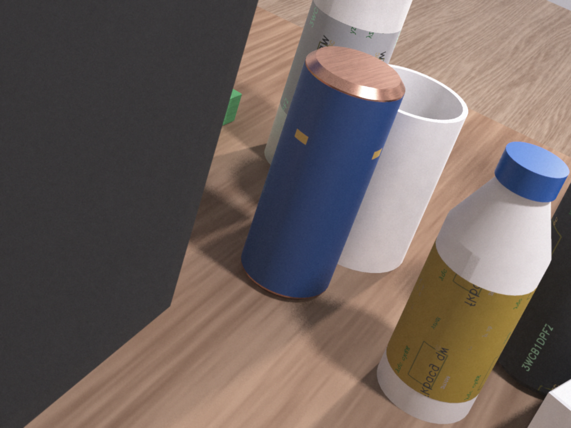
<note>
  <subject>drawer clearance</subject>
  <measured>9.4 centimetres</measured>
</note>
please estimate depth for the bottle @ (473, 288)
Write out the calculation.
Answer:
Real size: about 14.7 cm
Opposite edges: (405, 412), (546, 150)
Size in the image = sqrt((546 - 405)^2 + (412 - 150)^2) = 298 px
Focal length: about 940 px
Distance = focal length * real size / size in the image = 940 * 14.7 / 298 = 46.4 cm
